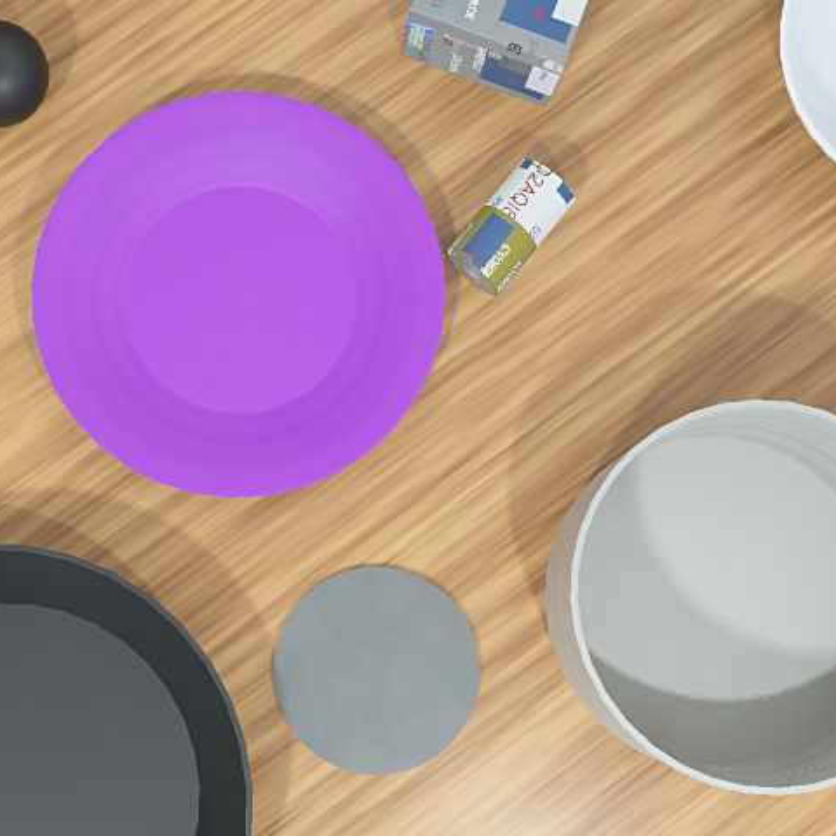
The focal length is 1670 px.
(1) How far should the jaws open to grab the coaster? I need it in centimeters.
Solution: Roughly 9.9 cm.
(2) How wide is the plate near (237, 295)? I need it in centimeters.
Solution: Roughly 20.1 cm.
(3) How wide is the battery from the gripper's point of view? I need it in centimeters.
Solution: Roughly 3.1 cm.
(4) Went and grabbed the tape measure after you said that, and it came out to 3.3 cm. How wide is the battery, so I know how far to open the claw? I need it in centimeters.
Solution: 3.3 cm.
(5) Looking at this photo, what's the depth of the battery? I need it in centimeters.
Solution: Roughly 84.9 cm.
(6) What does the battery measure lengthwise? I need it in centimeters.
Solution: Roughly 6.9 cm.
